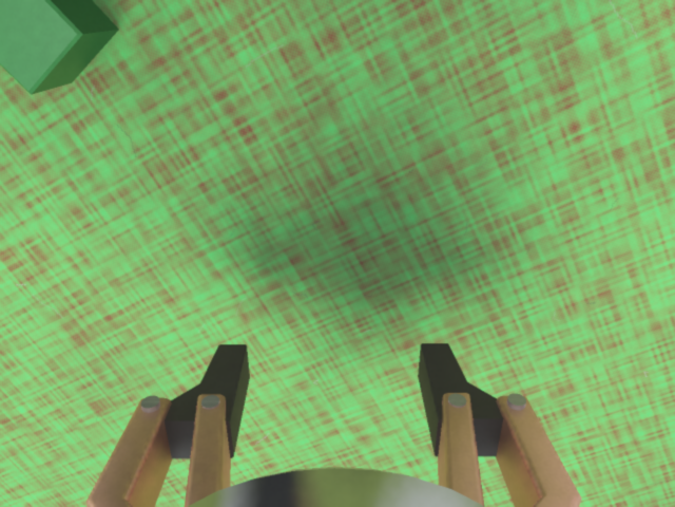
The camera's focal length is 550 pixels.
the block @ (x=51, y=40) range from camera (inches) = 5.9
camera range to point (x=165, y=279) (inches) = 8.3
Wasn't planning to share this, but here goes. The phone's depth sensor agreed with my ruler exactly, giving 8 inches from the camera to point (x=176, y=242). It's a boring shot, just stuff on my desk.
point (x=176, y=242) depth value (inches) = 8
